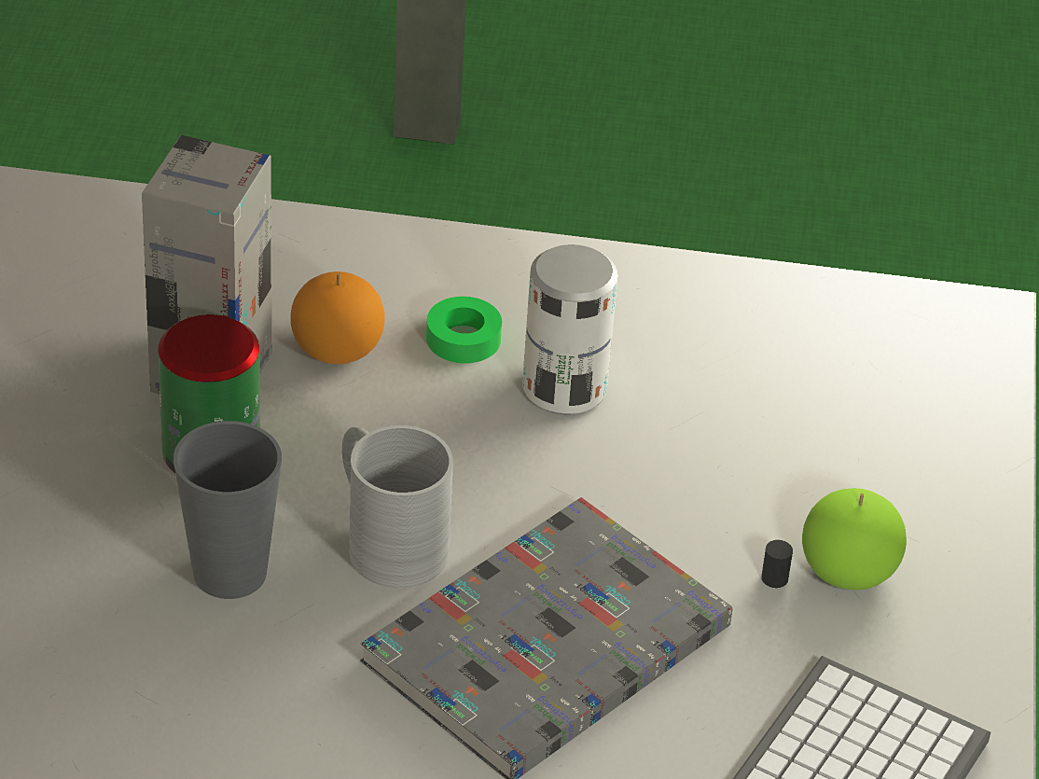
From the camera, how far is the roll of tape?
I'd estimate 2.29 meters.

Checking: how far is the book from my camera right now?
2.06 meters.

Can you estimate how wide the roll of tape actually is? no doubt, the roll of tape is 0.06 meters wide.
0.06 meters wide.

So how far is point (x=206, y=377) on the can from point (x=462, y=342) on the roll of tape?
0.26 meters

